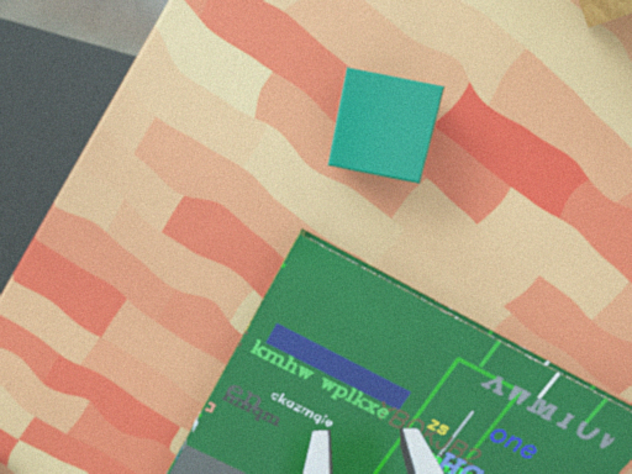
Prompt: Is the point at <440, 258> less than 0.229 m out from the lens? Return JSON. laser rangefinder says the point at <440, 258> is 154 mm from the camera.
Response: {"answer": true}

